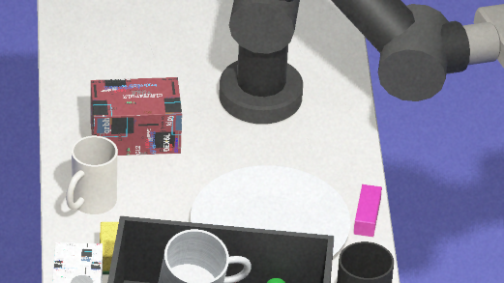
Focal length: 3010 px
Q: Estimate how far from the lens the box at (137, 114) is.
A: 4.42 meters.
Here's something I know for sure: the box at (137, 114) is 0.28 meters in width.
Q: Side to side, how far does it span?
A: You said it's 0.28 meters.
